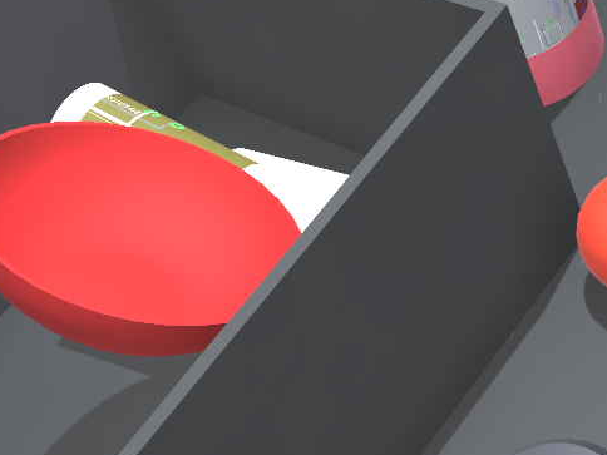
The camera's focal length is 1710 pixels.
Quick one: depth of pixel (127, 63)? ~1031mm
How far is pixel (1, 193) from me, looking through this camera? ~817mm
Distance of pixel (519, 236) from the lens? ~860mm
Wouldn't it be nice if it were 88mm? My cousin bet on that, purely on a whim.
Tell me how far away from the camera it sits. ~860mm
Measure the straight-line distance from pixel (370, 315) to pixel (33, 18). ~302mm
